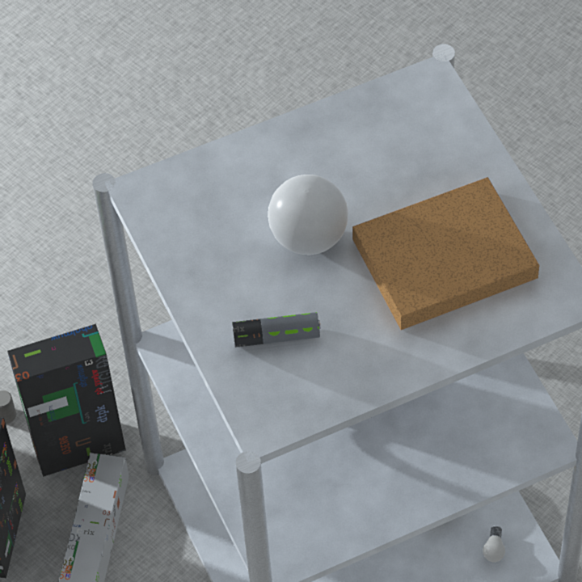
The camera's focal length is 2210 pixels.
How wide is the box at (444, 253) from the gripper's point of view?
roughly 13 centimeters
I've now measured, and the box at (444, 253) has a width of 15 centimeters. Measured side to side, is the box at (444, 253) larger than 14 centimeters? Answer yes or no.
yes
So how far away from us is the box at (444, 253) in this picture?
213 centimeters from the camera.
